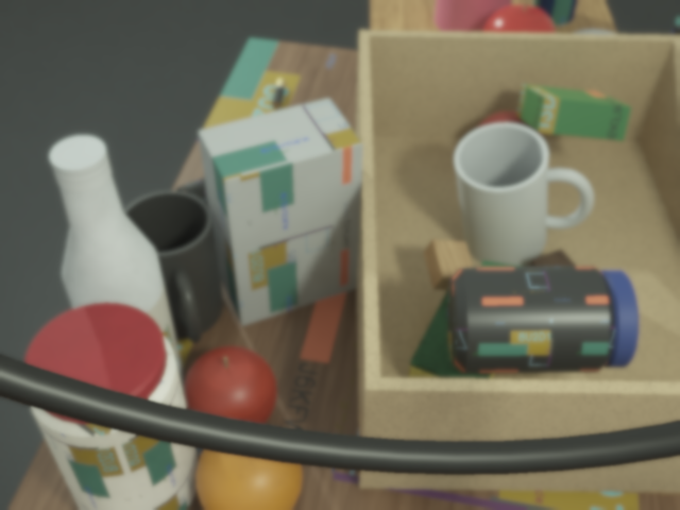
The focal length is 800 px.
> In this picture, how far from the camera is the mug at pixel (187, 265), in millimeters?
About 588 millimeters from the camera.
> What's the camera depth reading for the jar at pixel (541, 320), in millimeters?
About 500 millimeters from the camera.
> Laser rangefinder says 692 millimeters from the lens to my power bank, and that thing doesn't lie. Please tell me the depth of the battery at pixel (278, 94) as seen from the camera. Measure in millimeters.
About 864 millimeters from the camera.
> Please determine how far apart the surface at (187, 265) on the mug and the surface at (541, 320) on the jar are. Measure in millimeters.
It's about 257 millimeters.
